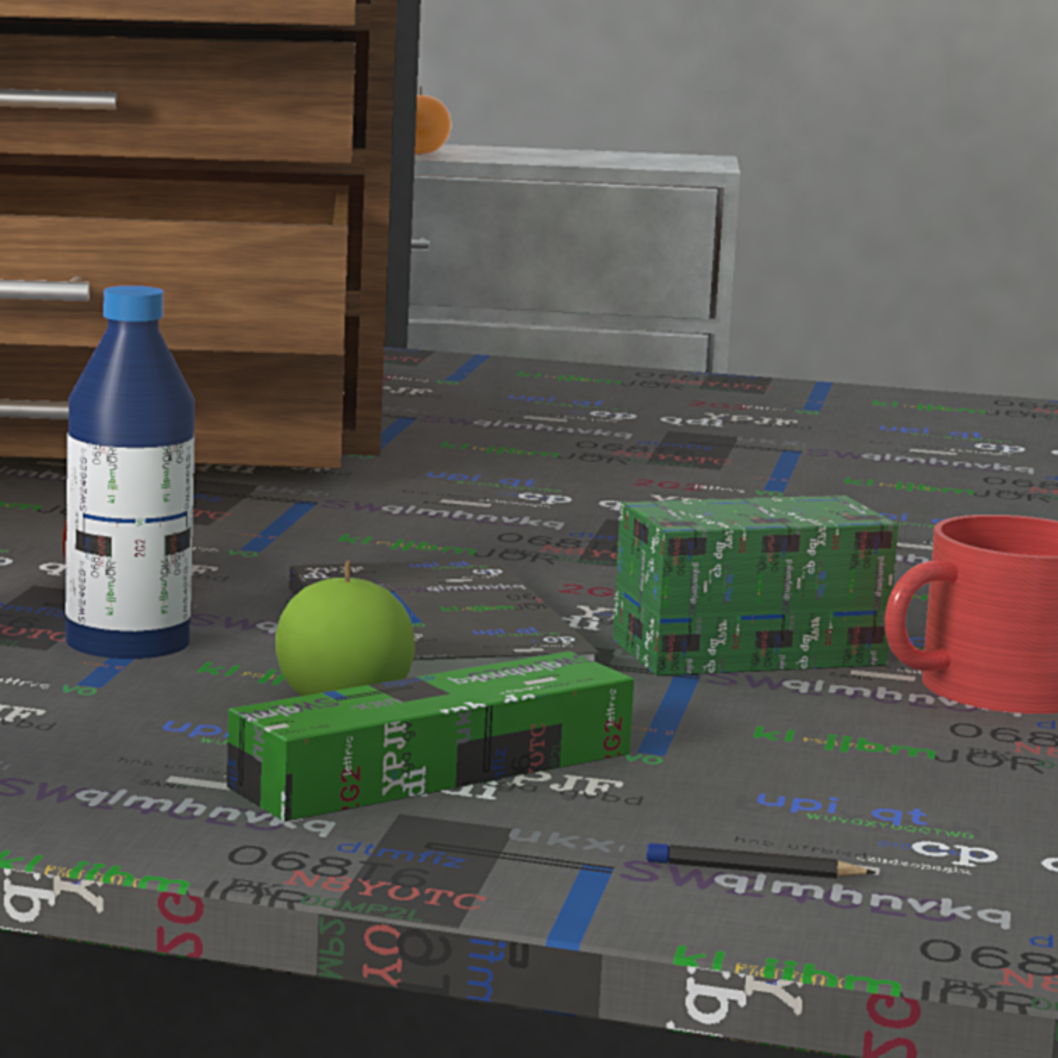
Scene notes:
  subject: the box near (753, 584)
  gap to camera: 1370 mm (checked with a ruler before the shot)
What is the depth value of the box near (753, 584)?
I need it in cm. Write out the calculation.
Depth = 137.0 cm (your figure)
Answer: 137.0 cm
